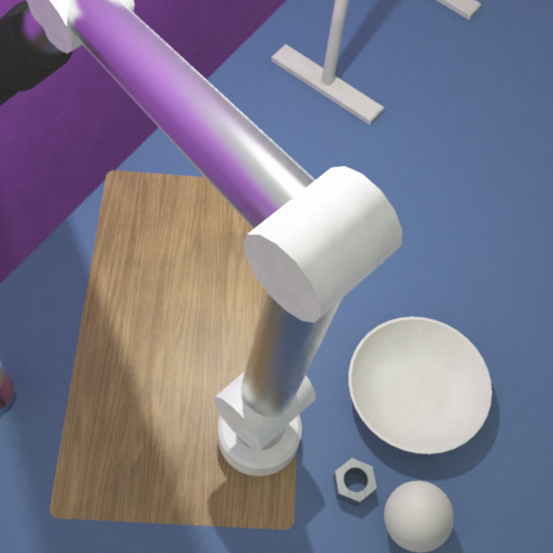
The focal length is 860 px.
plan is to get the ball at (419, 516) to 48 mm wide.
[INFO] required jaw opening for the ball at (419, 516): 64 mm
